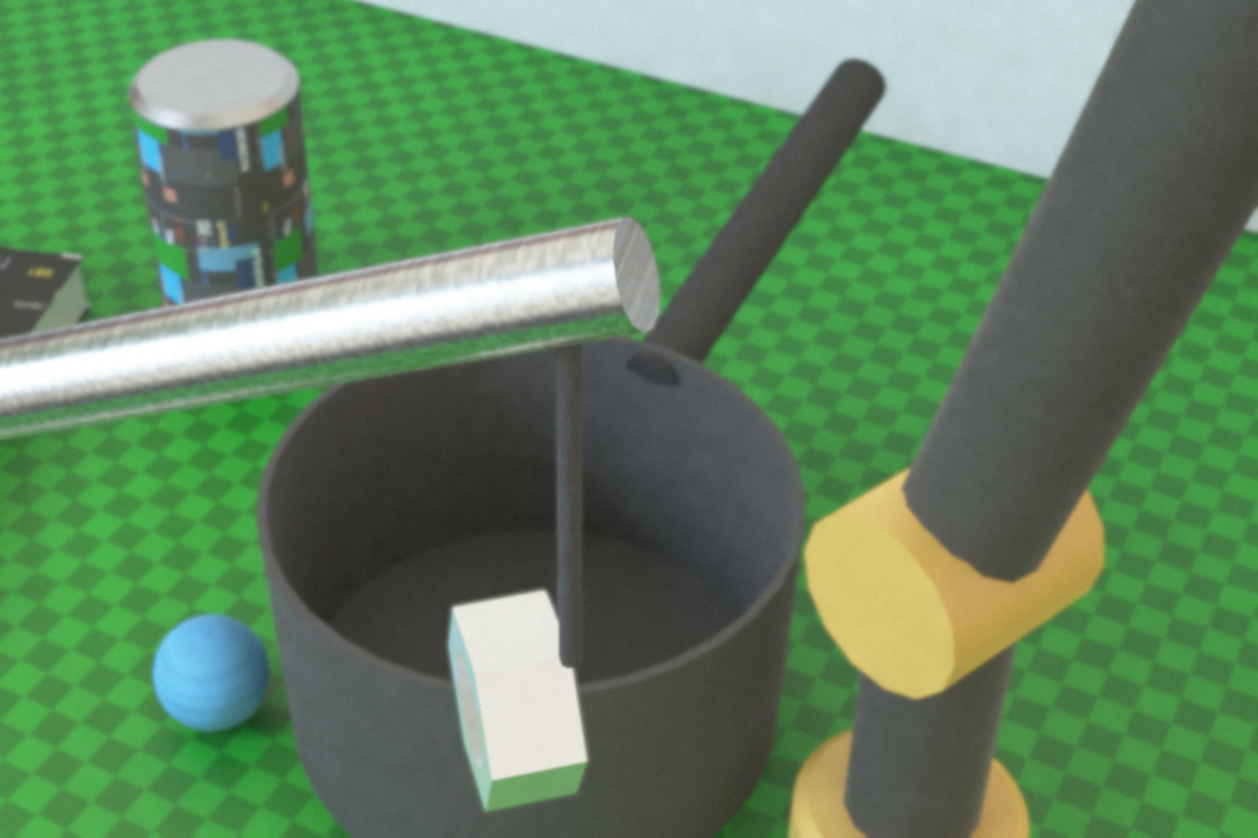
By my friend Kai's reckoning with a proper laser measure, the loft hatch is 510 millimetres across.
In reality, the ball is 37 millimetres wide.
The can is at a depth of 735 millimetres.
